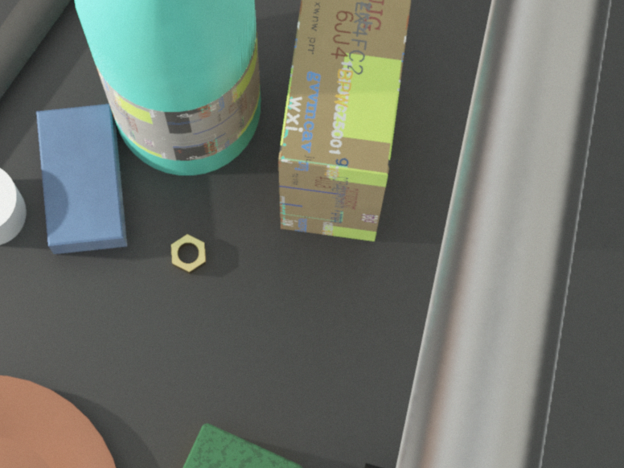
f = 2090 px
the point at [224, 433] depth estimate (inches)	46.4
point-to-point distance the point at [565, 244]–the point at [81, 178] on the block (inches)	20.6
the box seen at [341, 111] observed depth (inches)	41.9
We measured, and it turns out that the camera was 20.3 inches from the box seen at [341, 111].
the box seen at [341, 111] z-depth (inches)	20.3
